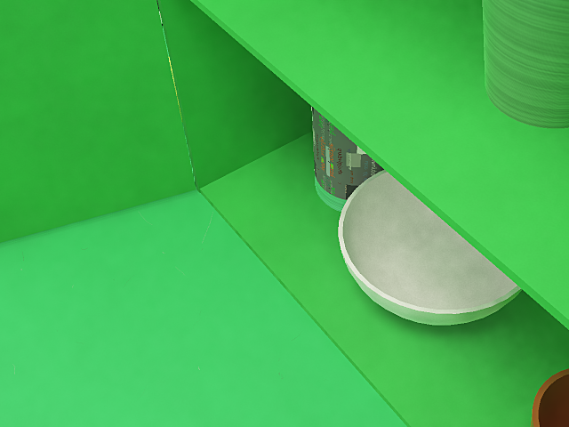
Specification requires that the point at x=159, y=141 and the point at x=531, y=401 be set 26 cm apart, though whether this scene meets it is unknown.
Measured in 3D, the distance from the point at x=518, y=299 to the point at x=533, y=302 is 1 cm.
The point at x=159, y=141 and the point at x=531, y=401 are 32 cm apart.
